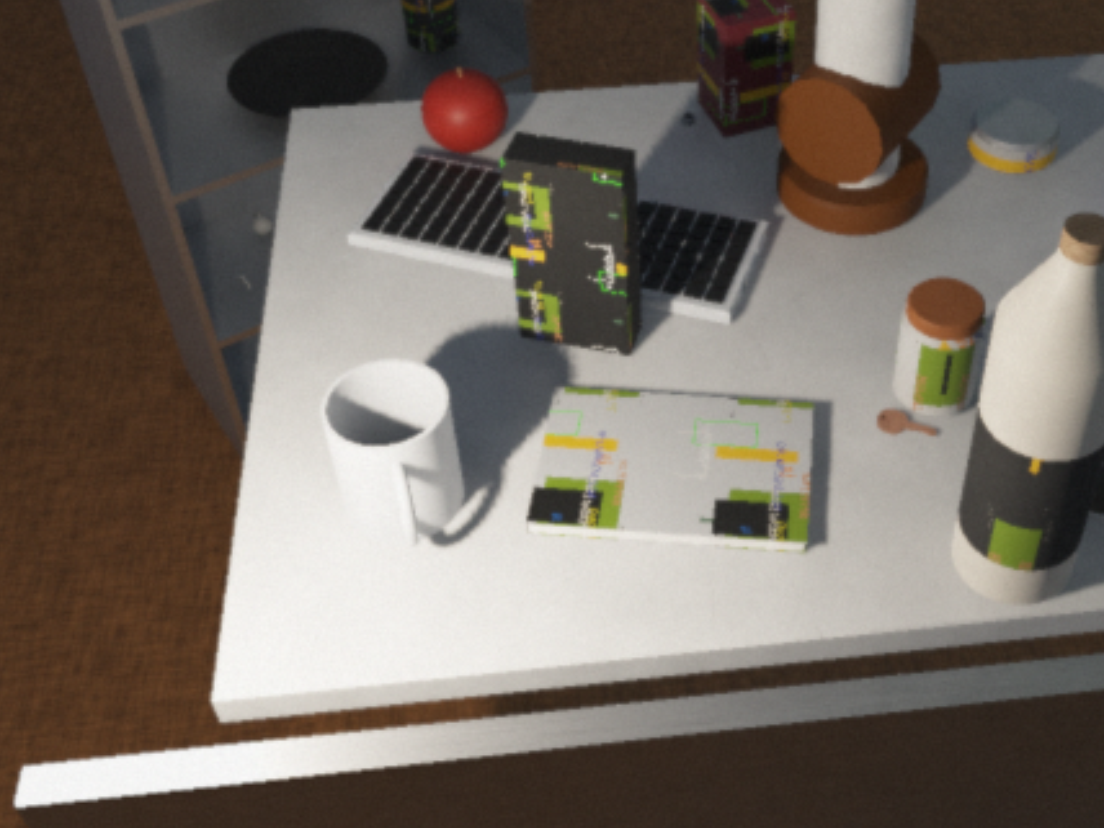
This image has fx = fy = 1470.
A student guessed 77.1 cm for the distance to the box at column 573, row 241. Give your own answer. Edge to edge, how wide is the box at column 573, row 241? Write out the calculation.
Distance from the camera ~ 116.5 cm
Opposite edges: (512, 245), (638, 241)
Size in the image = sqrt((638 - 512)**2 + (245 - 241)**2) = 126 px
Real size = distance from the camera * size in the image / focal length = 116.5 * 126 / 1470 = 10.0 cm
